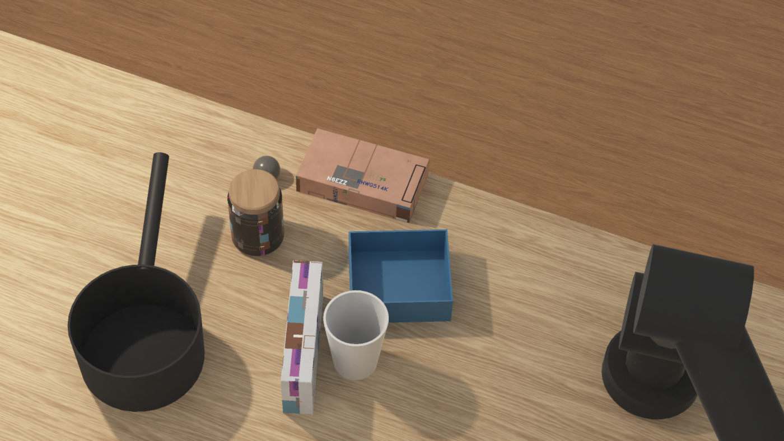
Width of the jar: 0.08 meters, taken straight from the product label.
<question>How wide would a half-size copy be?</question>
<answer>0.04 meters</answer>
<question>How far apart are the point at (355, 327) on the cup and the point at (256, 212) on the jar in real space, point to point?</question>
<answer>about 0.22 meters</answer>
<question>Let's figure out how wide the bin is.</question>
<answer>about 0.15 meters</answer>
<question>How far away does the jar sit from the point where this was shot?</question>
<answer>about 2.24 meters</answer>
